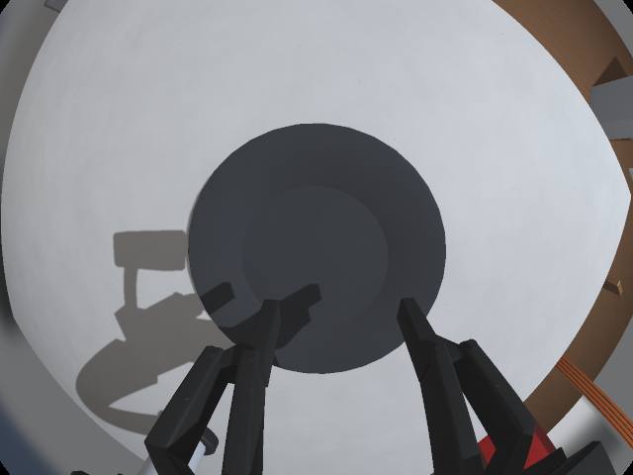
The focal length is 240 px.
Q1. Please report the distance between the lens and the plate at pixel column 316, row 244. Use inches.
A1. ~7 inches.

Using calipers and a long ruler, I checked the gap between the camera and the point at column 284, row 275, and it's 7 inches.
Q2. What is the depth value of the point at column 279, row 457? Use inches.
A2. ~9 inches.

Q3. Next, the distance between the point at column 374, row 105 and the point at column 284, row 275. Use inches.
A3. ~6 inches.

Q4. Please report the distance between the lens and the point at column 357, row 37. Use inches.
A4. ~6 inches.

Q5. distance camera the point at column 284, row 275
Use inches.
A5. 7 inches.

